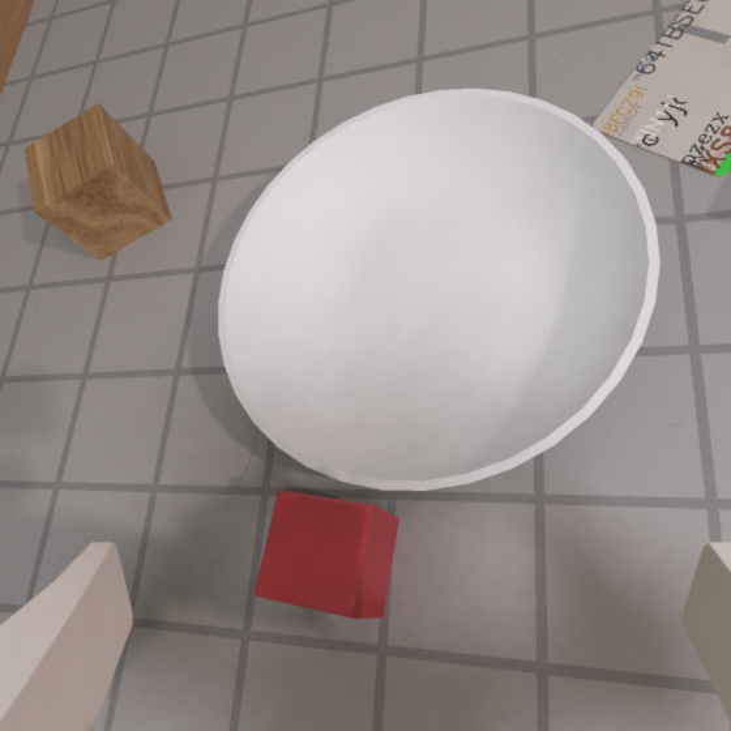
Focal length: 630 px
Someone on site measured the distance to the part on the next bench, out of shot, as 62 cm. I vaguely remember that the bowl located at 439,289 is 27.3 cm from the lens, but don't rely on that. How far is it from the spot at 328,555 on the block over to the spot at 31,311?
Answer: My estimate is 21.8 cm.
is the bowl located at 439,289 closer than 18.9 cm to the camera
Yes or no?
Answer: no
